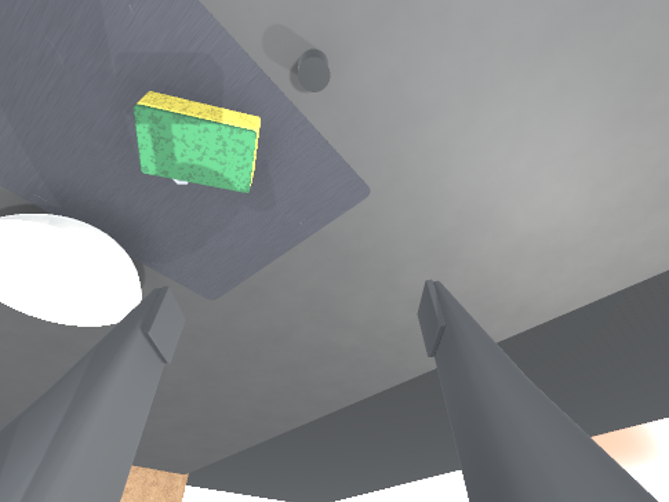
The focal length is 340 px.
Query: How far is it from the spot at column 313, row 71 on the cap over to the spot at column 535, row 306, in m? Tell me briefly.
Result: Around 0.475 meters, point to point.
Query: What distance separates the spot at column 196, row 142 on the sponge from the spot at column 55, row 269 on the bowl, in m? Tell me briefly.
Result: About 0.286 meters, straight-line.
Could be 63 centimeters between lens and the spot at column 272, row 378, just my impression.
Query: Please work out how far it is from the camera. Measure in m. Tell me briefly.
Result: 0.654 meters.
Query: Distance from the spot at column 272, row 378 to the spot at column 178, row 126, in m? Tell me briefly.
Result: approx 0.514 meters
